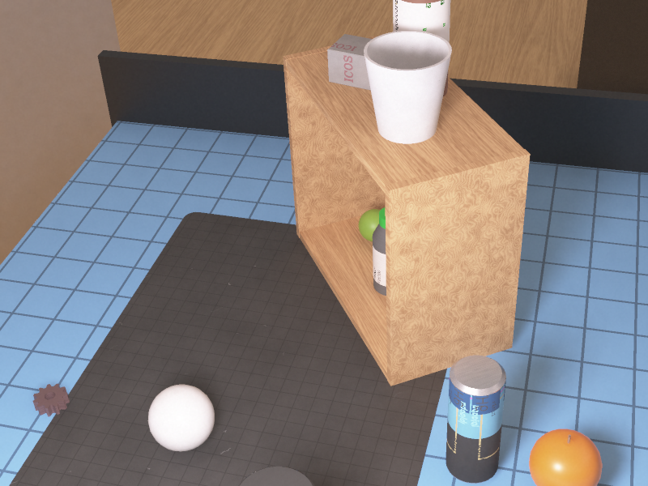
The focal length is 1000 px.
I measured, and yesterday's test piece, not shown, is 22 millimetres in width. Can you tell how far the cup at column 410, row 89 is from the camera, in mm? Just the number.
975
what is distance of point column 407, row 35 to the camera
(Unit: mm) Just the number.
1027
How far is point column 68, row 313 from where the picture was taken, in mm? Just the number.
1243
